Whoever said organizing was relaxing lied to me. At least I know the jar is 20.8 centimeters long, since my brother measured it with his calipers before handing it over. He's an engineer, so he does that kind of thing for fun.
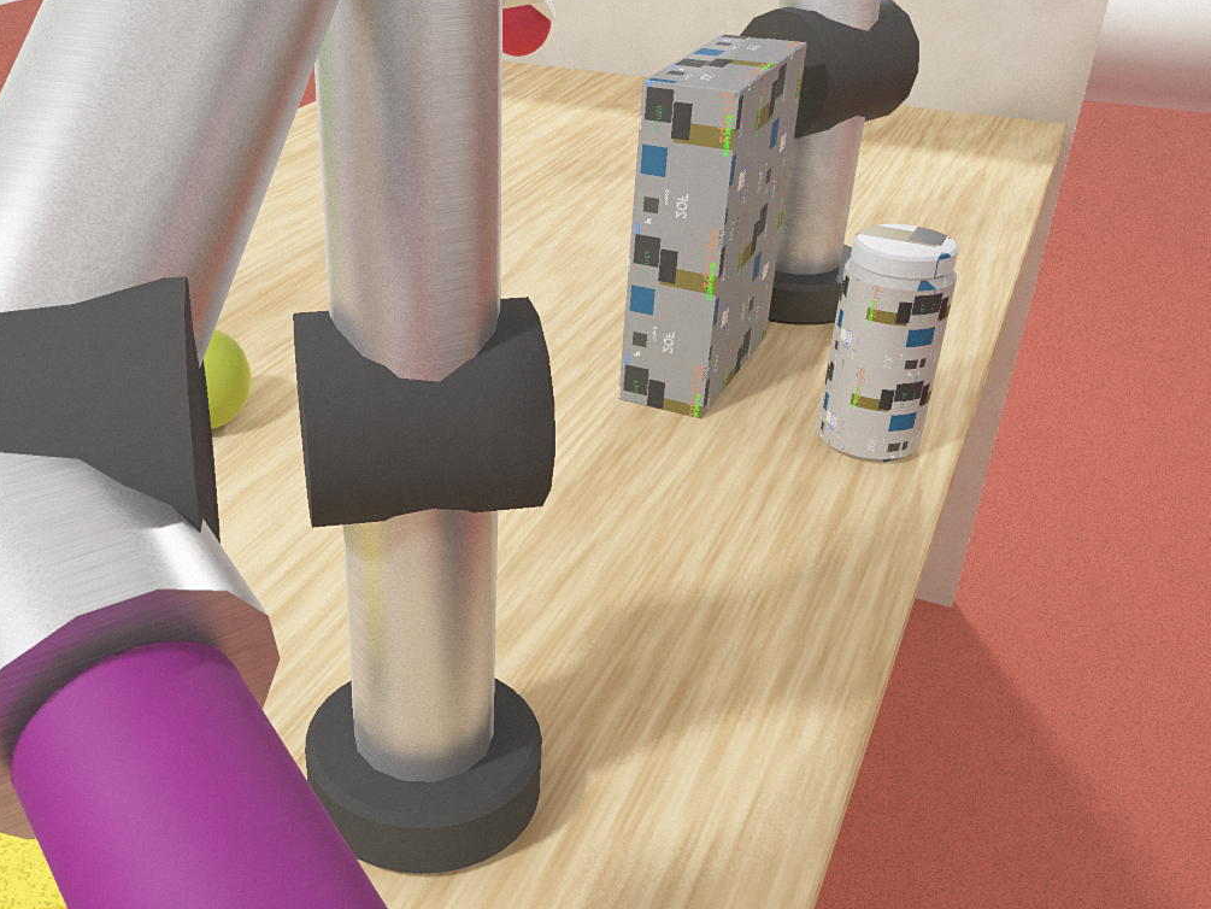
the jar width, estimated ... 8.9 centimeters
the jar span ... 20.8 centimeters
